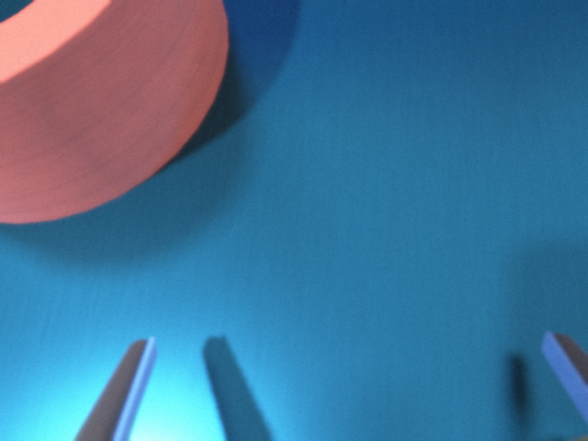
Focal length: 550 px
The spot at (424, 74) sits 13.7 centimetres from the camera.
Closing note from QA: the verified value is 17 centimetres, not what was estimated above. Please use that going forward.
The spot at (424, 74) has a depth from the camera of 17 centimetres.
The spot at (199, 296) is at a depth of 15.2 centimetres.
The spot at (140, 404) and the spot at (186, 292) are 4.6 centimetres apart.
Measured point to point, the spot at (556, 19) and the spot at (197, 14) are 11.1 centimetres apart.
